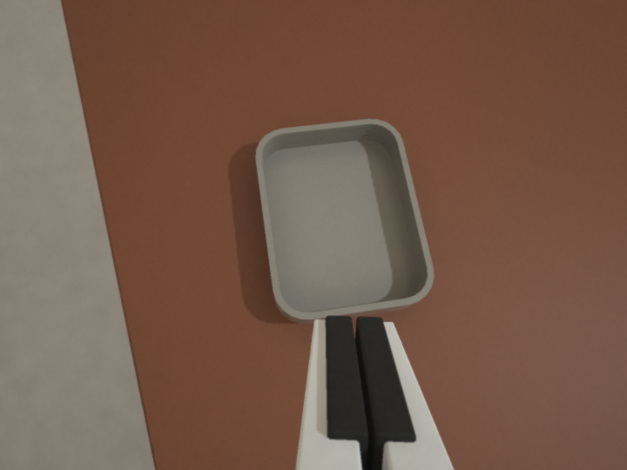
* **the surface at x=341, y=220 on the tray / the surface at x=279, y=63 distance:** 13.6 cm
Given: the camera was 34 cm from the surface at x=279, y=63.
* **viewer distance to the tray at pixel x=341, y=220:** 30.2 cm
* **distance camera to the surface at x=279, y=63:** 34 cm
